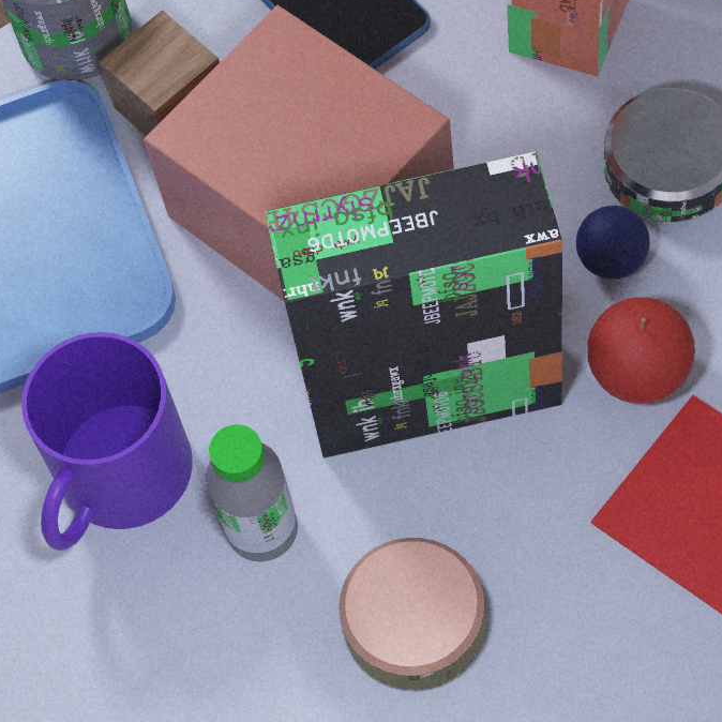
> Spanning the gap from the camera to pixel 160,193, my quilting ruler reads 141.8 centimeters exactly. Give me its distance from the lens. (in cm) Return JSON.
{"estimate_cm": 141.8}
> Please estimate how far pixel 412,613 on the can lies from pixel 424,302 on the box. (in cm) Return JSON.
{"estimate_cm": 19.1}
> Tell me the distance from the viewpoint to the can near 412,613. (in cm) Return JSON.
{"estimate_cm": 123.6}
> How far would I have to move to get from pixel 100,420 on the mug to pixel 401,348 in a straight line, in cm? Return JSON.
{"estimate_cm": 23.3}
